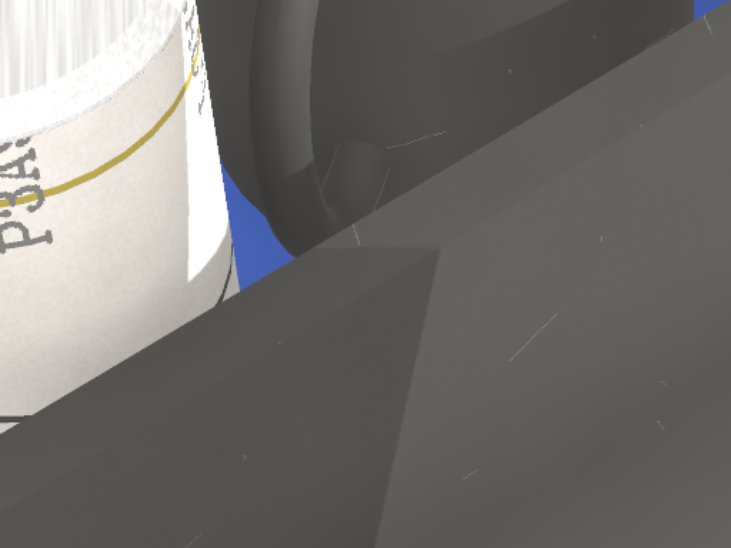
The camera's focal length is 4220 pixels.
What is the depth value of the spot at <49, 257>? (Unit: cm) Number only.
63

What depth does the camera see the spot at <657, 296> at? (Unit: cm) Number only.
69

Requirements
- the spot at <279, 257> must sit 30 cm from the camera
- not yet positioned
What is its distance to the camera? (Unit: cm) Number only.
75

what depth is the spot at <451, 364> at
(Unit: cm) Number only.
67

